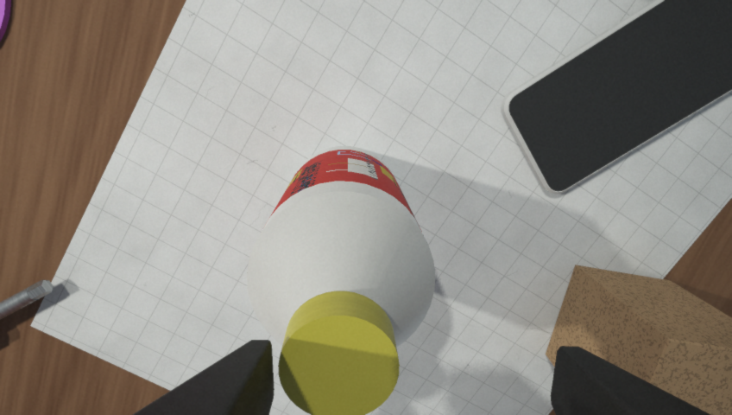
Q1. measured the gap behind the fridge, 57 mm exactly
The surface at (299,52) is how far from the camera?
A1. About 242 mm from the camera.

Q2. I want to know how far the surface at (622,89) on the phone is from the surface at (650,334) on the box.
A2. ~131 mm

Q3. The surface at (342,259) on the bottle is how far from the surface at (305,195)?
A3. My estimate is 33 mm.

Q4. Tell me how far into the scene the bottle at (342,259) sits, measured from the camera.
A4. Close to 129 mm.

